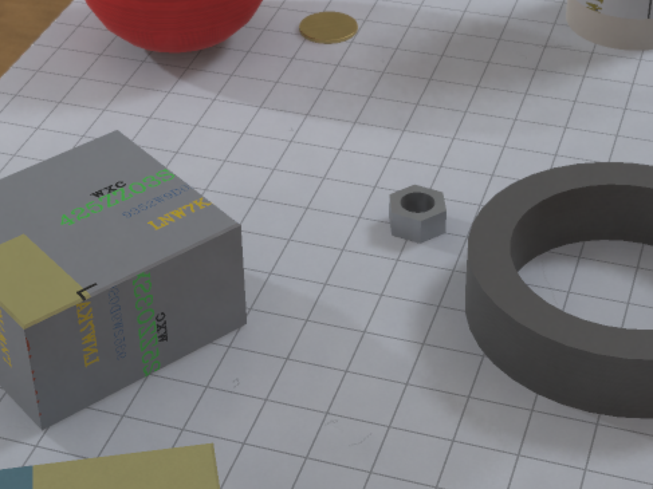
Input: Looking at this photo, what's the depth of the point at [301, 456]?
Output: Approximately 45 centimetres
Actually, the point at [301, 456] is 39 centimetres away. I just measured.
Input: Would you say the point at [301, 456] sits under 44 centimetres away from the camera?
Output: Yes
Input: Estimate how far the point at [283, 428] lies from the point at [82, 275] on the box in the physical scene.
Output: Approximately 7 centimetres
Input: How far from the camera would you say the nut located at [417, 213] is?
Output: Approximately 46 centimetres
